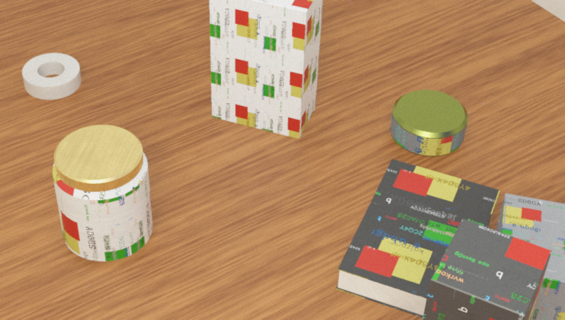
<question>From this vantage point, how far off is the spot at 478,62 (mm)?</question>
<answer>1219</answer>
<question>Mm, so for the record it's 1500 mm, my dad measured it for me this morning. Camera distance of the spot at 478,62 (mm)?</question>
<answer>1500</answer>
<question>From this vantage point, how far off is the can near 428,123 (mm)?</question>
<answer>1318</answer>
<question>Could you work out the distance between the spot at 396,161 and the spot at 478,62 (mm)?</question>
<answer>317</answer>
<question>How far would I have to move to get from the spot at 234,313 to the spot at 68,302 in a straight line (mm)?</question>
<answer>192</answer>
